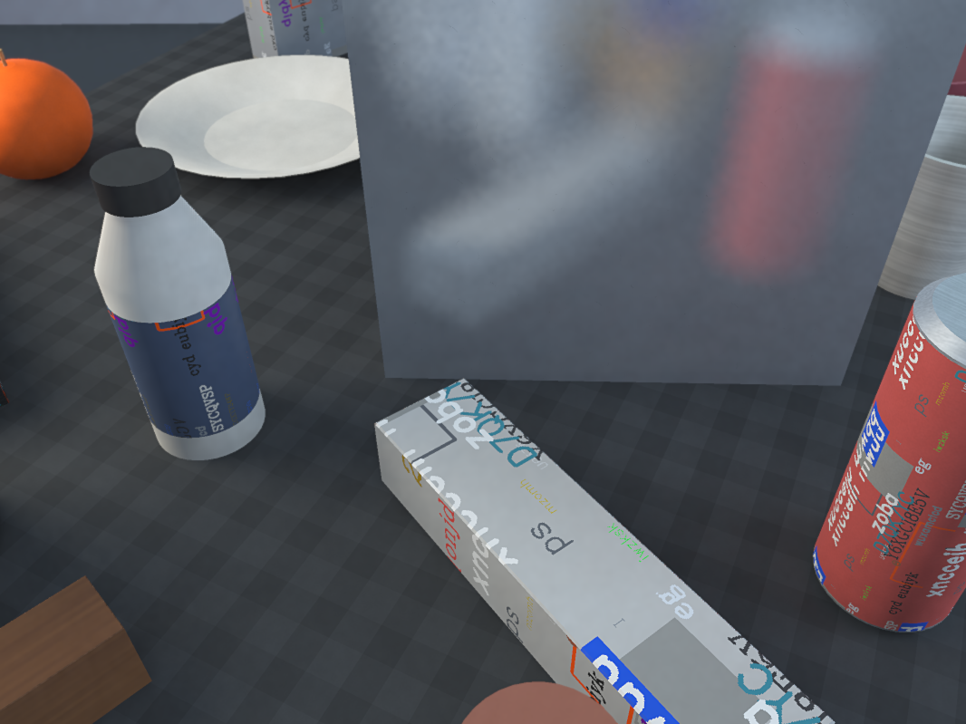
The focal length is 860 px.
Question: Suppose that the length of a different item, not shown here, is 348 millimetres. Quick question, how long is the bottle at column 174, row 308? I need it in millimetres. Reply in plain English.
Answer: 140 millimetres, roughly.

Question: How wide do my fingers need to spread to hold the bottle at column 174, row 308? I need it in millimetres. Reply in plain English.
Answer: 49 millimetres

